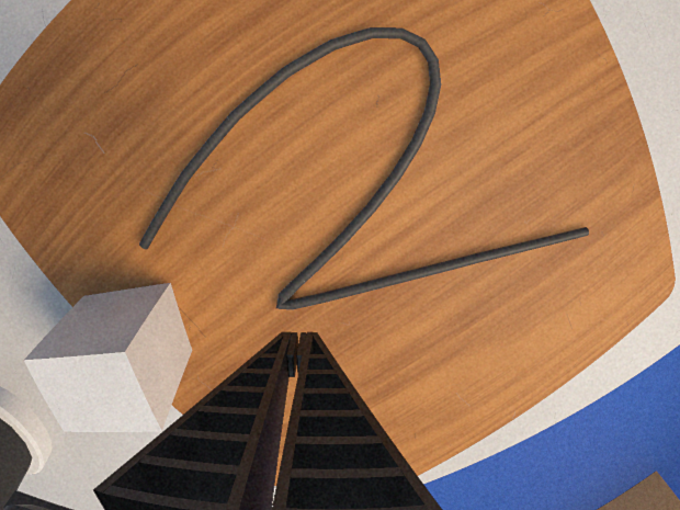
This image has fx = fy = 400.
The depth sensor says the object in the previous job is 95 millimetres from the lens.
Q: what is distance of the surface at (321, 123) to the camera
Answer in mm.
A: around 187 millimetres
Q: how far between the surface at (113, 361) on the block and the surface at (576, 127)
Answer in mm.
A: around 268 millimetres
